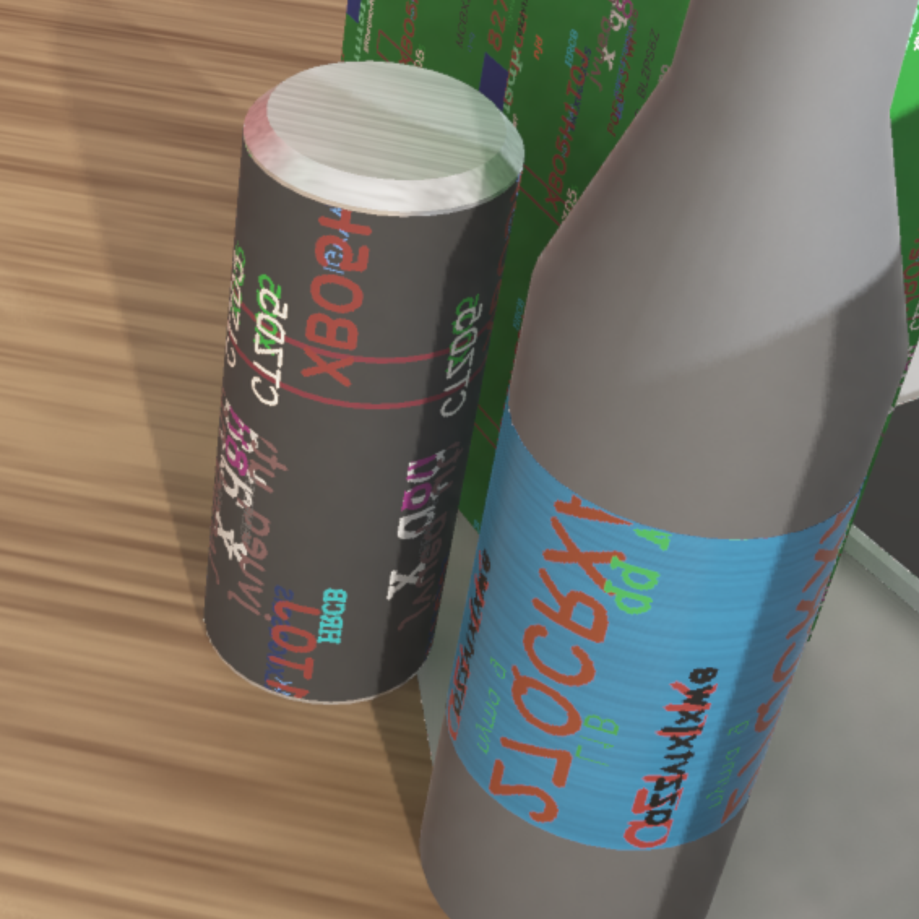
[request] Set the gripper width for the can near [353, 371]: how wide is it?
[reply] It measures about 5.1 cm.
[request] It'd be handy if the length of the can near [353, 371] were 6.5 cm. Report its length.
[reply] Probably 13.8 cm.
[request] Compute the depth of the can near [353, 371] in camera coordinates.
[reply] The can near [353, 371] sits about 36.1 cm away.
